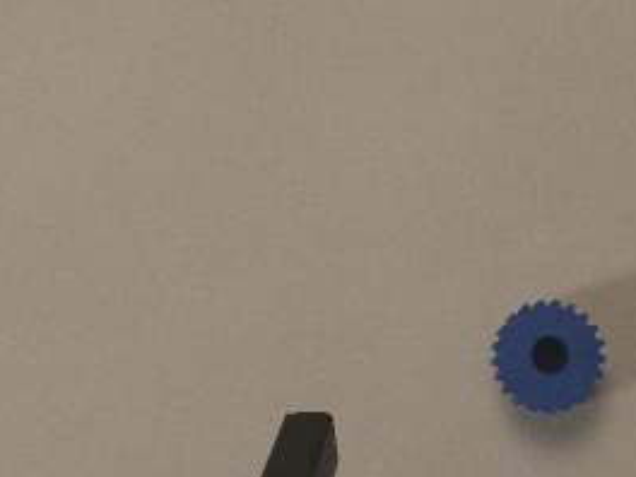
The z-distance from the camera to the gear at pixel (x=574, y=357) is 190 millimetres.
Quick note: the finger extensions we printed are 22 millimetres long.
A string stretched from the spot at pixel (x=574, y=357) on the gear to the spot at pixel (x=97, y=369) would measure 123 millimetres.
